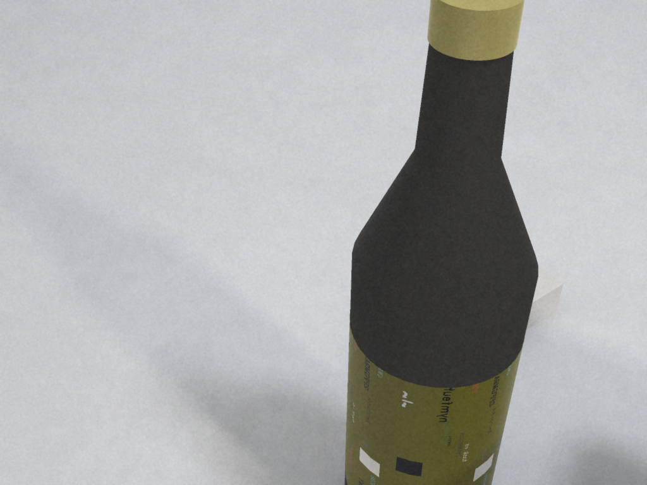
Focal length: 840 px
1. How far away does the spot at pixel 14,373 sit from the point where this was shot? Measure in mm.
The spot at pixel 14,373 is at a depth of 541 millimetres.
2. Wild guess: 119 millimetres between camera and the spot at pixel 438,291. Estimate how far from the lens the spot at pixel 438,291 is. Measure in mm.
The distance from the camera to the spot at pixel 438,291 is 313 millimetres.
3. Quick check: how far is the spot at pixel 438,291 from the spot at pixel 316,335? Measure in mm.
From the spot at pixel 438,291 to the spot at pixel 316,335 it is 263 millimetres.
